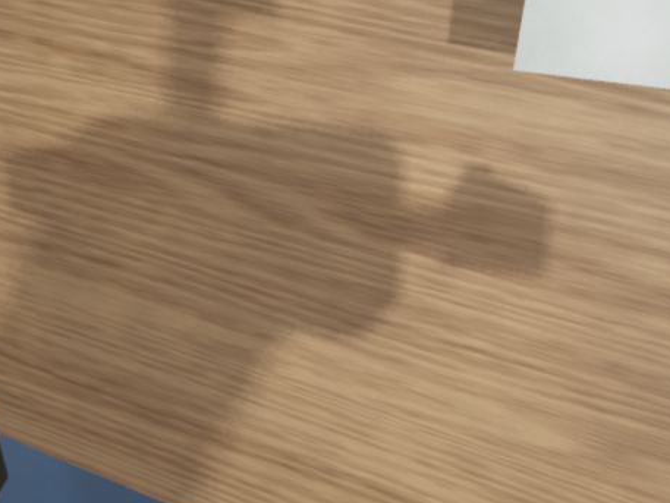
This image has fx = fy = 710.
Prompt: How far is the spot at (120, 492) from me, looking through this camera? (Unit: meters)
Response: 1.653 meters

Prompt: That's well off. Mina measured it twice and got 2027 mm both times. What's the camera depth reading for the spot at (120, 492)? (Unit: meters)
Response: 2.027 meters

